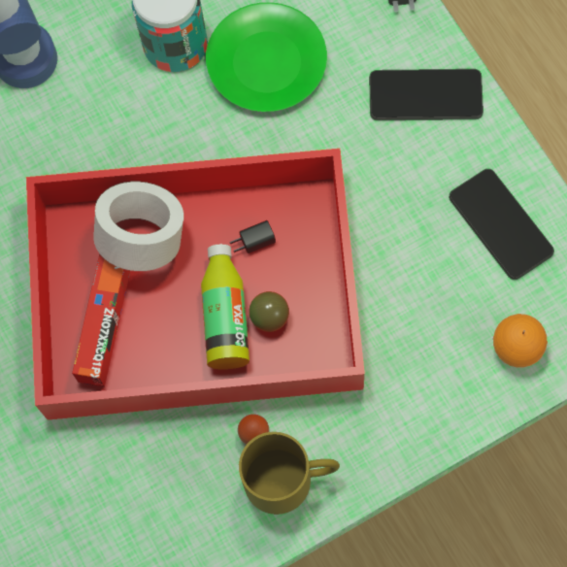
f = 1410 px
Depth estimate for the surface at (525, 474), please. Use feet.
about 7.9 ft
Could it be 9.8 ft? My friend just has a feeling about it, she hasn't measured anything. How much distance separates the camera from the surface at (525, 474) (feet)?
about 7.9 ft
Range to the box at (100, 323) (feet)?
about 5.8 ft
